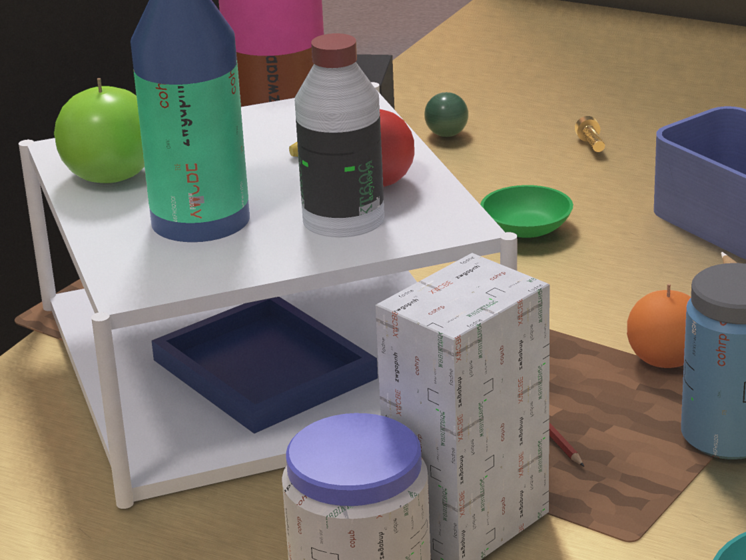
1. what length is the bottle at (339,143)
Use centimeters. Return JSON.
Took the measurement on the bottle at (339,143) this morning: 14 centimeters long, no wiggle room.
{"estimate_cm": 14}
